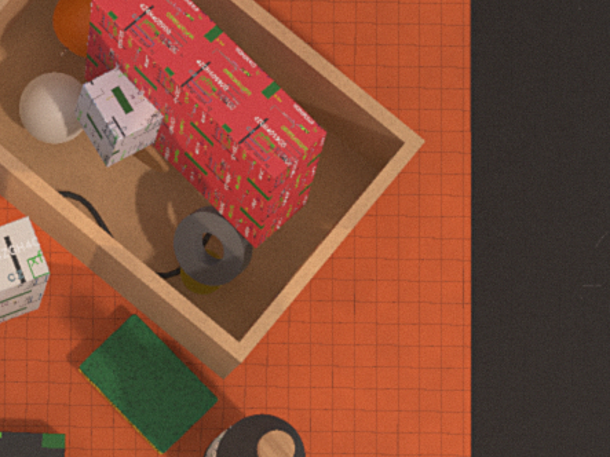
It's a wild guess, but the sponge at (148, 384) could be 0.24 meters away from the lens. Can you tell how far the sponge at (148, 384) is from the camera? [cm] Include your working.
Actual span ≈ 11.3 cm
Edges: (105, 340), (189, 427)
Span in pixels = √((189 - 105)² + (427 - 340)²) = 121 px
Focal length ≈ 3200 px
Distance from the camera = focal length × actual span / span in pixels = 3200 × 11.3 / 121 = 298.8 cm
